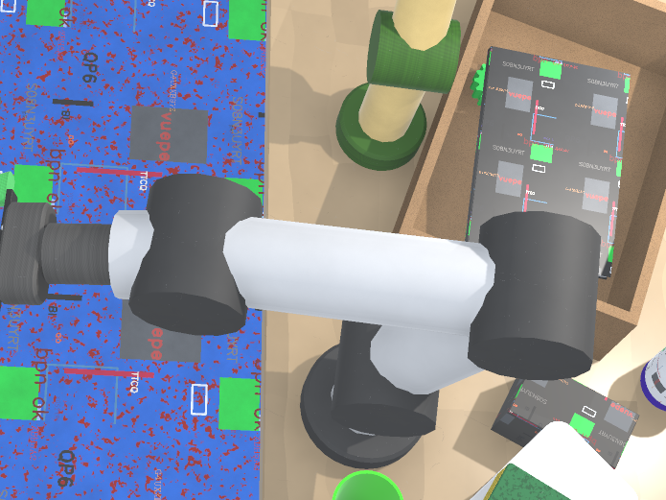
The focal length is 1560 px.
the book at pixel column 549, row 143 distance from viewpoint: 5.7 ft
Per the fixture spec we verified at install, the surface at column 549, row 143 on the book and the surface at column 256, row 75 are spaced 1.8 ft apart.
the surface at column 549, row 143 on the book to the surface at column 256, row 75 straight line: 1.8 ft
